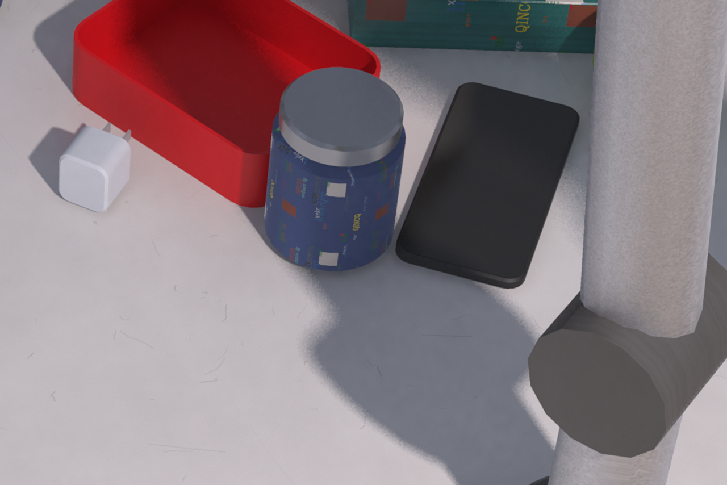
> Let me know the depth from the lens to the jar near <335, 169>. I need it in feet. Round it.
5 feet
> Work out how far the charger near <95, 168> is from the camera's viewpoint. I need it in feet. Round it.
5 feet
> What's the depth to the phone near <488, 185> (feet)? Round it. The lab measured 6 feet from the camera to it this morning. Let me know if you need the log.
6 feet
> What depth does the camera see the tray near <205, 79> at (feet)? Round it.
6 feet
